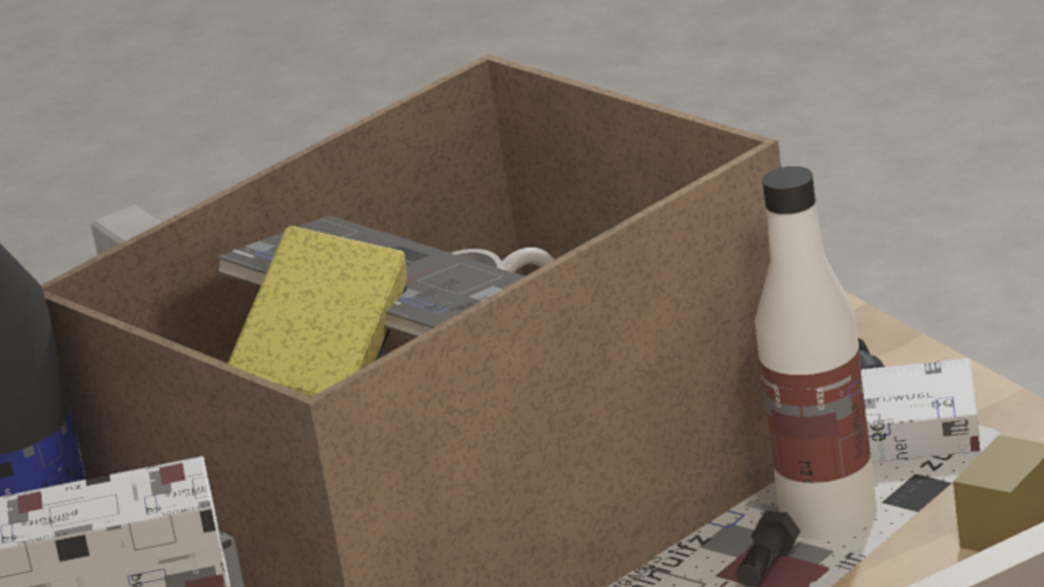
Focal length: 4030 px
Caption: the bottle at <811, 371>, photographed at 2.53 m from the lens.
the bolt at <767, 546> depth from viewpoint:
2.56 m
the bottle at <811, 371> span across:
0.06 m
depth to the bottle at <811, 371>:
2.53 m
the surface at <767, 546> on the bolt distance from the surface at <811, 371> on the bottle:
0.12 m
